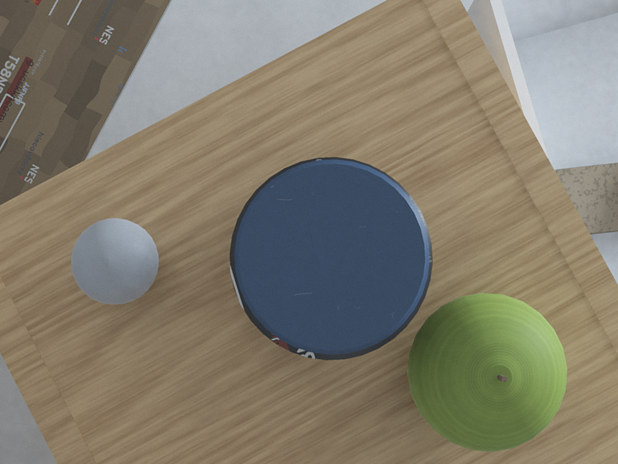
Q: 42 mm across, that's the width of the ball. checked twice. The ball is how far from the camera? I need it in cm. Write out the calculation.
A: Actual size ≈ 4.2 cm (given)
Opposite edges: (71, 261), (158, 261)
Size in pixels = 158 - 71 = 87 px
Focal length ≈ 1020 px
Depth = focal length * actual size / size in pixels = 1020 * 4.2 / 87 = 49.2 cm
